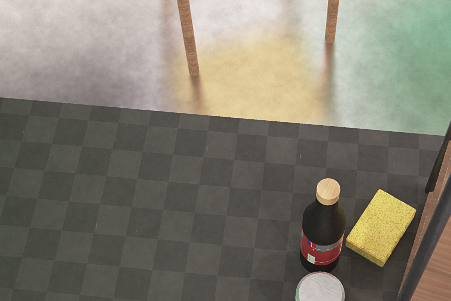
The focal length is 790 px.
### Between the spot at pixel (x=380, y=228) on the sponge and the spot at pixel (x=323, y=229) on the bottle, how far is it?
16.7 centimetres

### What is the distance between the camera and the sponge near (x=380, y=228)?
120 centimetres

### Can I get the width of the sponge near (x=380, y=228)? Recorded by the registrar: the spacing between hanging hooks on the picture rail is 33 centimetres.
6.7 centimetres

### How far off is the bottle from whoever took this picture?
106.1 centimetres

